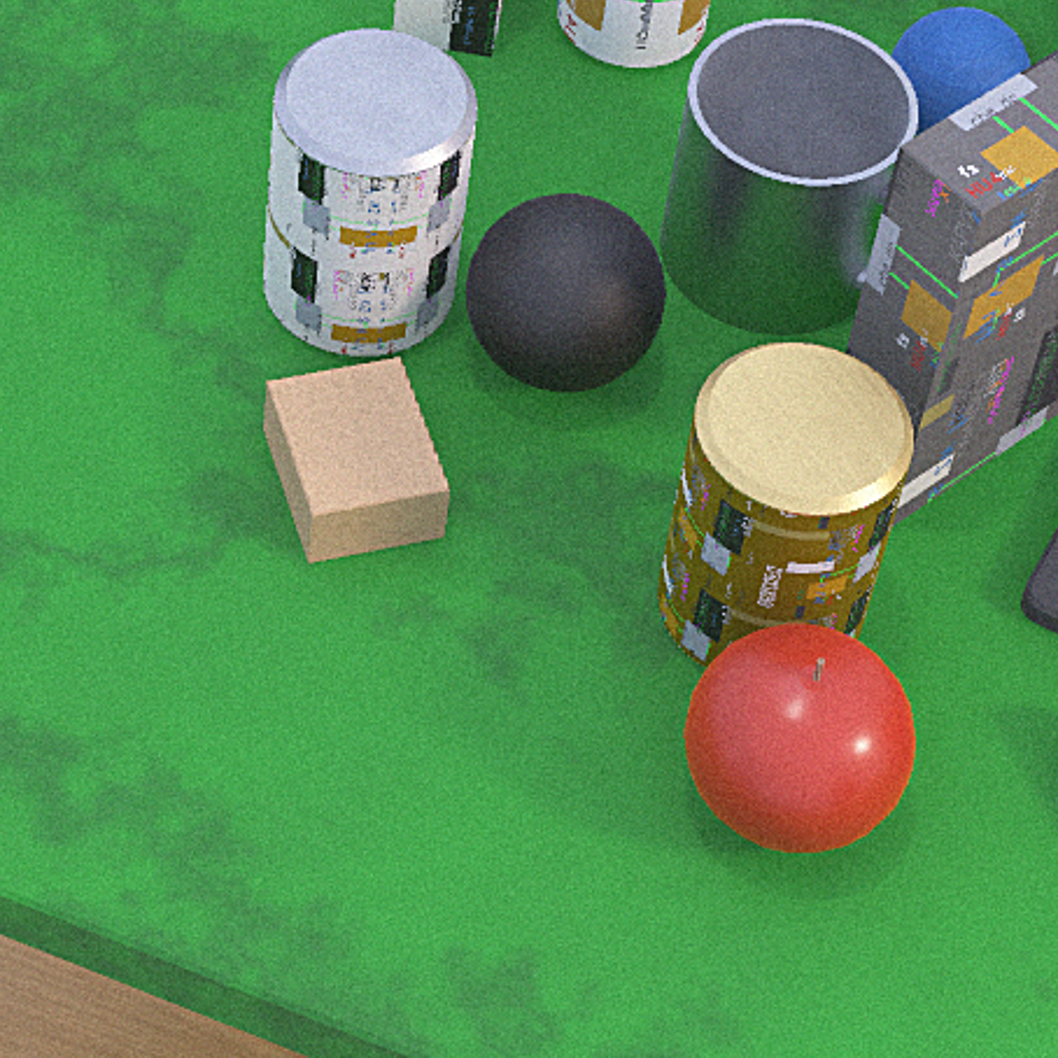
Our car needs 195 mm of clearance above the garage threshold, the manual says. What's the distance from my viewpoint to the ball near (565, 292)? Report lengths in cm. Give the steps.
True size ≈ 7.2 cm
Opposite edges: (467, 292), (665, 292)
Size in the image = 665 - 467 = 198 px
Focal length ≈ 3510 px
Distance = focal length * true size / size in the image = 3510 * 7.2 / 198 = 127.6 cm
